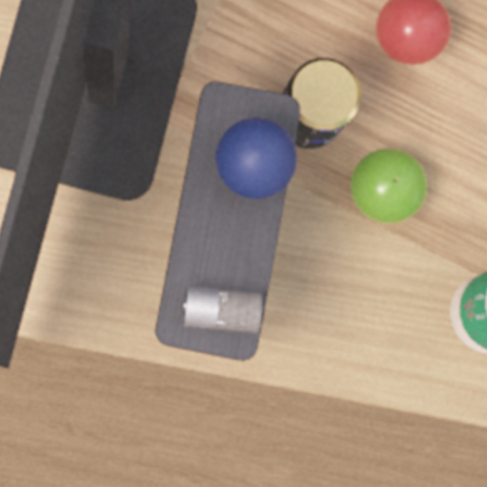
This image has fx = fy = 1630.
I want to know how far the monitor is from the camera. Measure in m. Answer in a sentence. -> Its depth is about 1.35 meters.
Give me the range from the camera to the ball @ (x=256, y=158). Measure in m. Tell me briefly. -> Roughly 1.3 meters from the viewpoint.
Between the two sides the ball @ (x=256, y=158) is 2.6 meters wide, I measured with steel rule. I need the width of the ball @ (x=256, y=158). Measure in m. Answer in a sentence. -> About 0.06 meters, going by the photo. Is 2.6 meters a typo?
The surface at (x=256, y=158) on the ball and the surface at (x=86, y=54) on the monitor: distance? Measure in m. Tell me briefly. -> Estimated: 0.17 meters.
